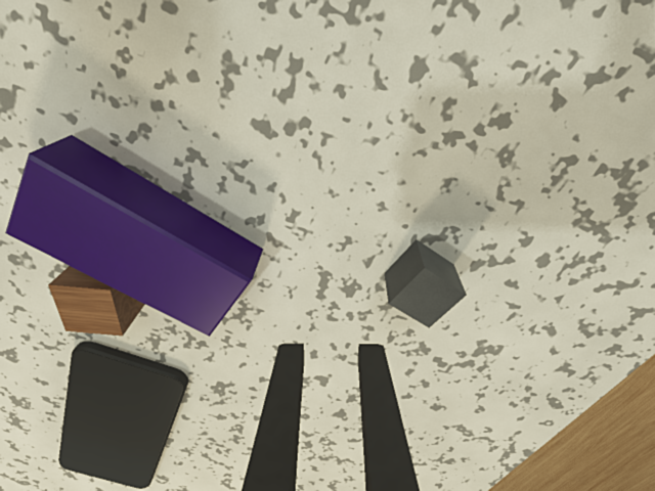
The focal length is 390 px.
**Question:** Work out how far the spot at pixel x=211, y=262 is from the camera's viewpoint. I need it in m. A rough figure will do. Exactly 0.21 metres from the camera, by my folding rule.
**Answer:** 0.21 metres.

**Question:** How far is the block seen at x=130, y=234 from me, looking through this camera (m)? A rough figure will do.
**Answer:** 0.2 metres.

